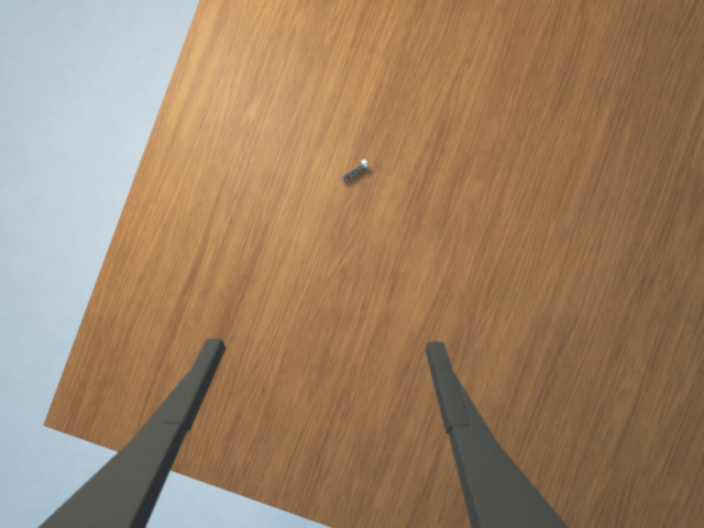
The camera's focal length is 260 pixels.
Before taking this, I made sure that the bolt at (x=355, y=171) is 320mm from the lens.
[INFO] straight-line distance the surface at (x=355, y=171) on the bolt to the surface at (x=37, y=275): 1579mm
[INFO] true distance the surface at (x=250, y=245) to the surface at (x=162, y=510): 1516mm
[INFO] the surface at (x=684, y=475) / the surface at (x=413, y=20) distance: 666mm
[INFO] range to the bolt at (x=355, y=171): 320mm
